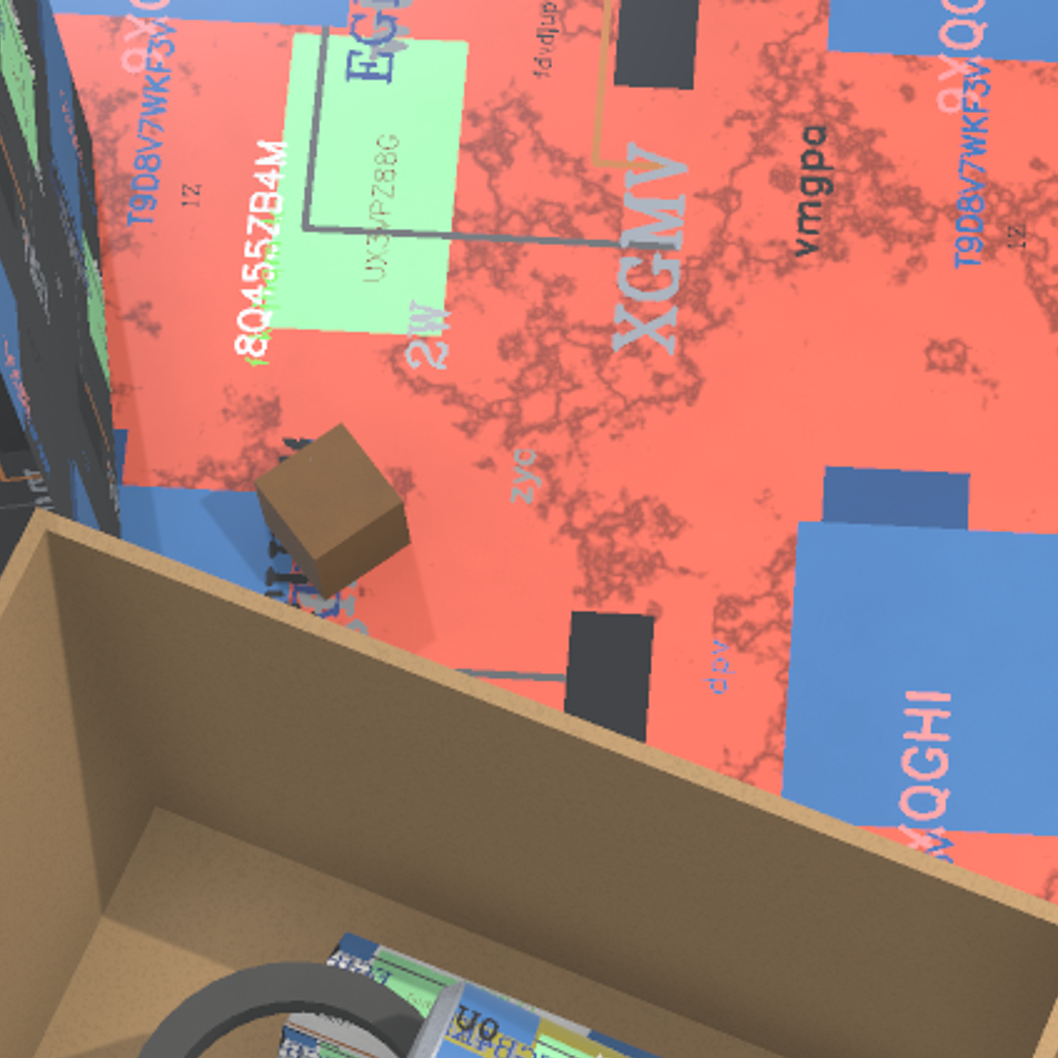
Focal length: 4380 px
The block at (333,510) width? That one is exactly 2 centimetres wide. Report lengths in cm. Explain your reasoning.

Real span ~ 2.0 cm (as stated)
No estimate is needed, so the answer is 2.0 cm.
